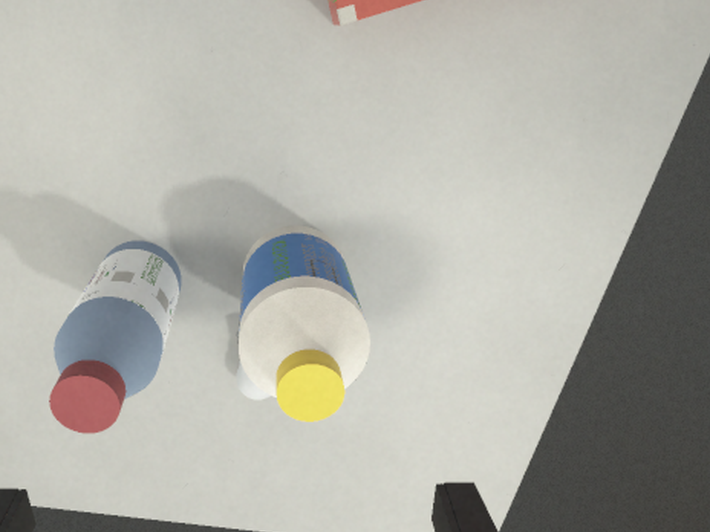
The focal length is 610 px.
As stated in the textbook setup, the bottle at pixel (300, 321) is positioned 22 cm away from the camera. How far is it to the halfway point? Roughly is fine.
11 cm
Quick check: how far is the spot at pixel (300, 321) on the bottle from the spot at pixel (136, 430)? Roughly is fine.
16 cm
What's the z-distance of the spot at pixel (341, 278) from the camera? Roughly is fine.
25 cm
